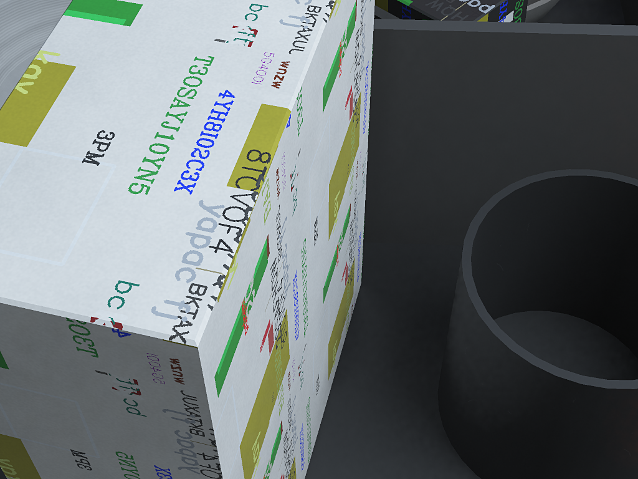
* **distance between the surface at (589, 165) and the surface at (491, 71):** 0.07 metres
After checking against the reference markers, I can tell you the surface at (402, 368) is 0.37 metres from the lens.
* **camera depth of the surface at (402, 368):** 0.37 metres
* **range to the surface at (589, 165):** 0.37 metres
